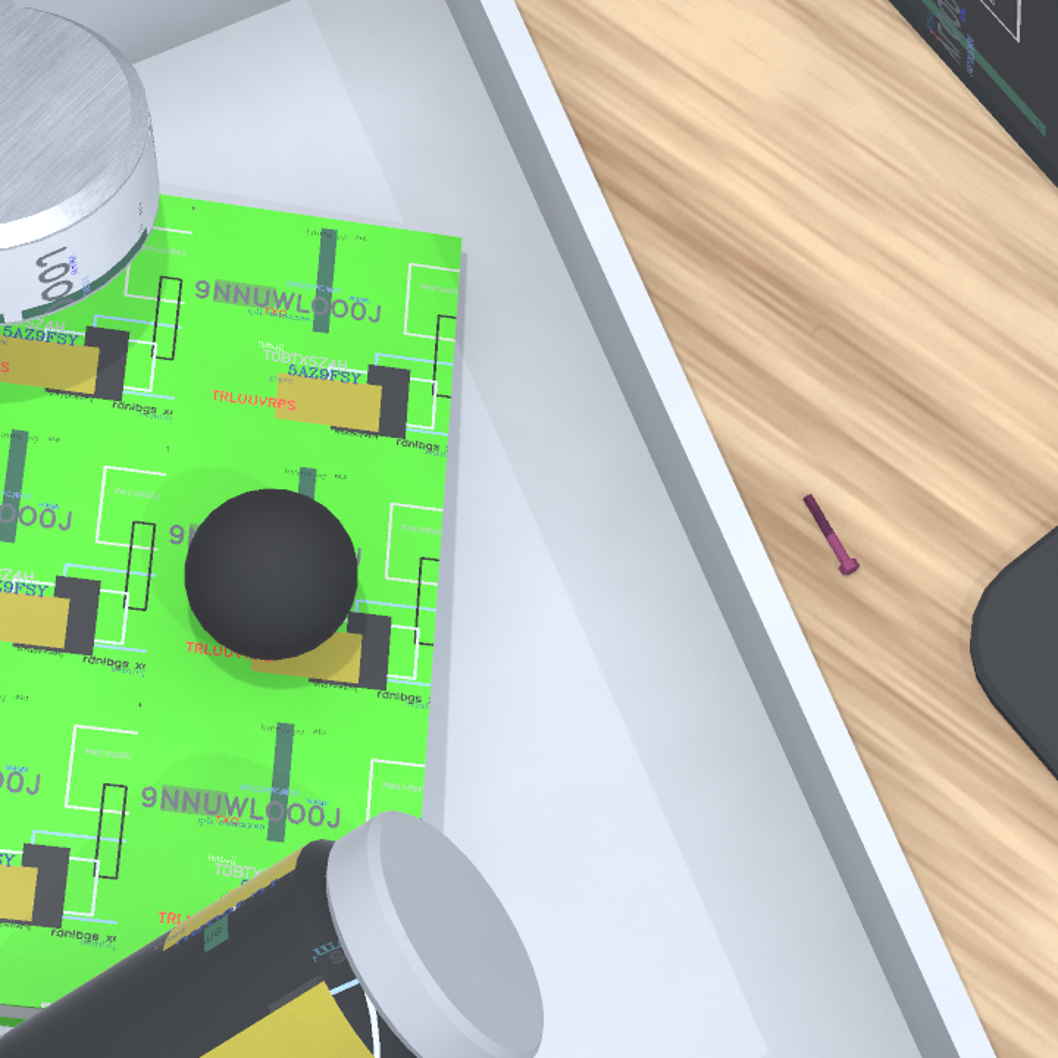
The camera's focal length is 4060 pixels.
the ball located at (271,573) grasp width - 4.2 cm.
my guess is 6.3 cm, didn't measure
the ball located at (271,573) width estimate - 4.2 cm.
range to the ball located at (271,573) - 99.1 cm.
